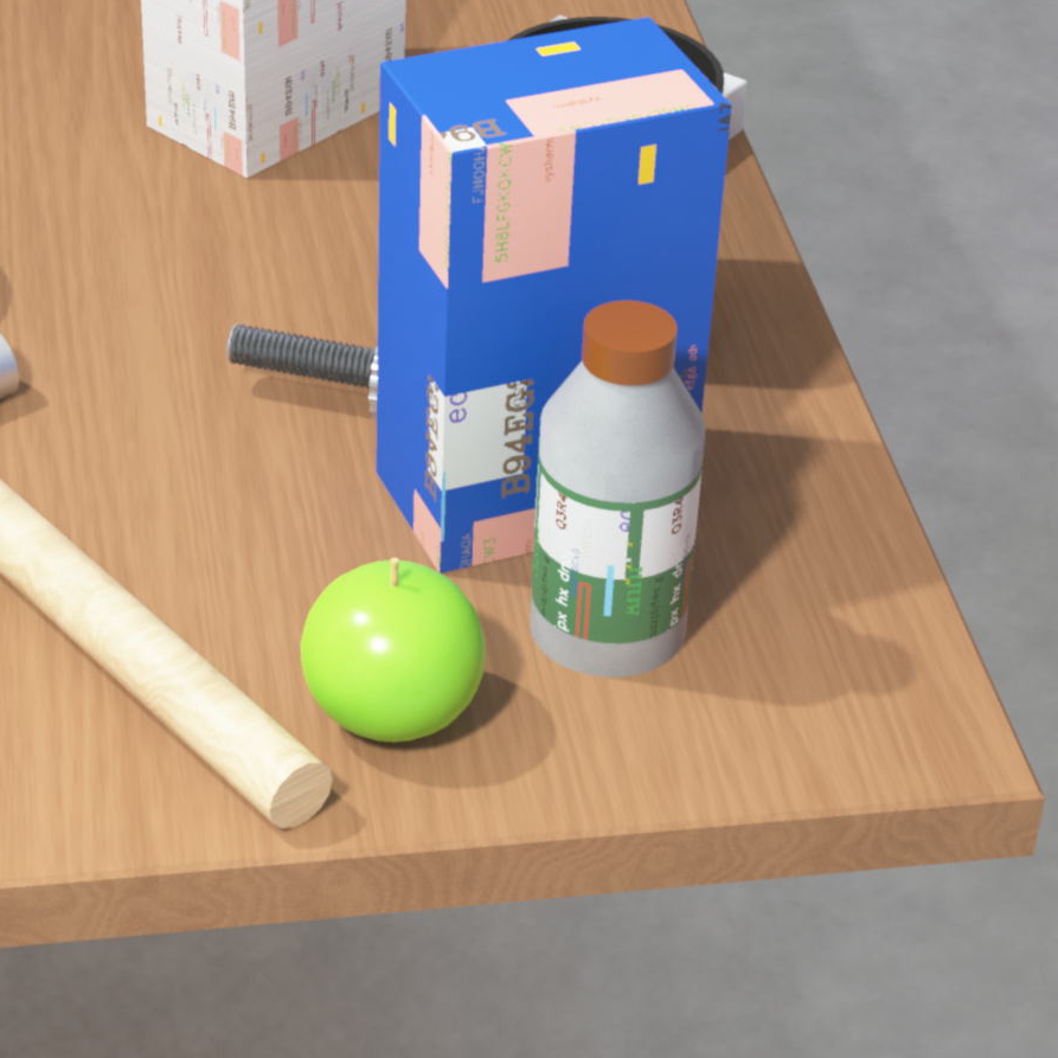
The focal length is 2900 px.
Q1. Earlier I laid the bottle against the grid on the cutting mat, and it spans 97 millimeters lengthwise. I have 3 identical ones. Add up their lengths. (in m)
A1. 0.291 m

